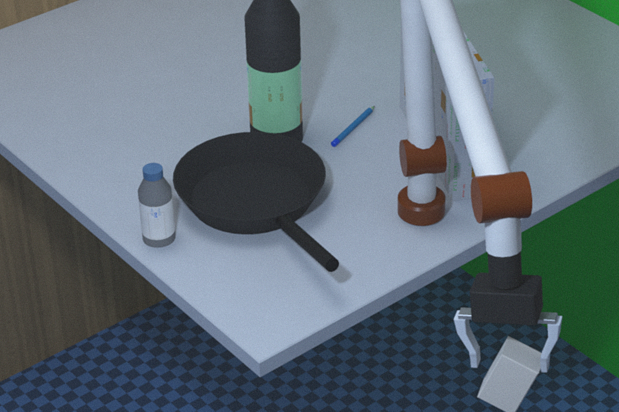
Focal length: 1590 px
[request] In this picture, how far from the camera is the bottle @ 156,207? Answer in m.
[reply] 2.36 metres.
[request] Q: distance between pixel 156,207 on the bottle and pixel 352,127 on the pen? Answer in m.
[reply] 0.43 metres.
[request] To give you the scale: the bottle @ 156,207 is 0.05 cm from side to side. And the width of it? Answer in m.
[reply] It looks closer to 0.05 metres, so I'd double-check that 0.05 cm.
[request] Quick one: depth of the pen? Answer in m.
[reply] 2.66 metres.
